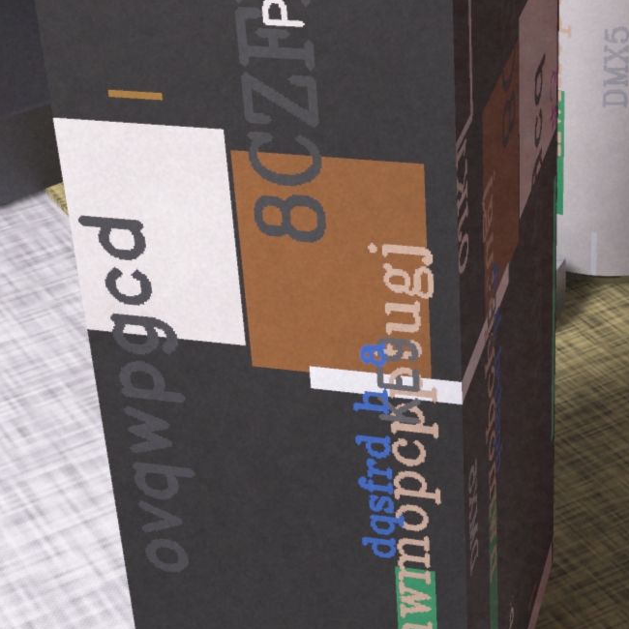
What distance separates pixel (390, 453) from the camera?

Approximately 0.277 m.

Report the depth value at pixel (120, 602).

Approximately 0.397 m.

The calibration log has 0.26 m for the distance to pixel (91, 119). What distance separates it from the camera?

0.26 m.

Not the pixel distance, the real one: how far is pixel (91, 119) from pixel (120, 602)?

Approximately 0.167 m.

